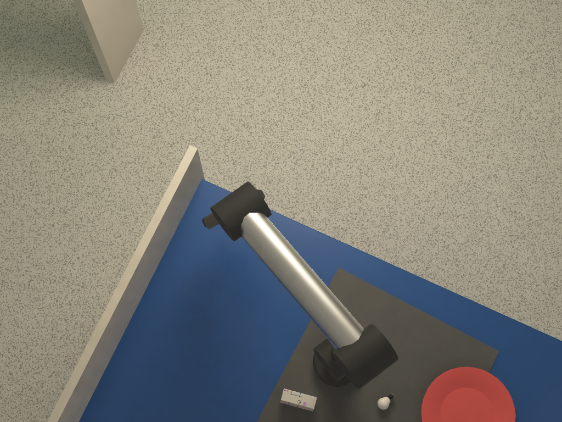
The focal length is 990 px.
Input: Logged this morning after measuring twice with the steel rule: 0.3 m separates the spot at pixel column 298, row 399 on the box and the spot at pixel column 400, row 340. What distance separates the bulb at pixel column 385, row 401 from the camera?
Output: It's 2.34 m away.
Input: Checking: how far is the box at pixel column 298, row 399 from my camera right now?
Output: It's 2.29 m away.
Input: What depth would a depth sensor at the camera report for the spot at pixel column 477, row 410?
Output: It's 2.36 m away.
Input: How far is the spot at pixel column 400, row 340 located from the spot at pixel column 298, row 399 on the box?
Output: 0.3 m
